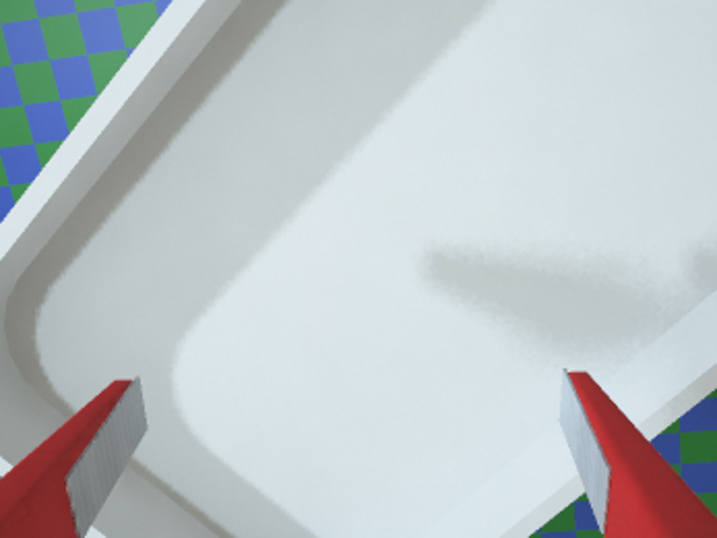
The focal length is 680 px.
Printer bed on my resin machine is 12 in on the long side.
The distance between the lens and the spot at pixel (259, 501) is 11.1 in.
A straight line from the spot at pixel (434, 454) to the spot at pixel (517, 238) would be 3.6 in long.
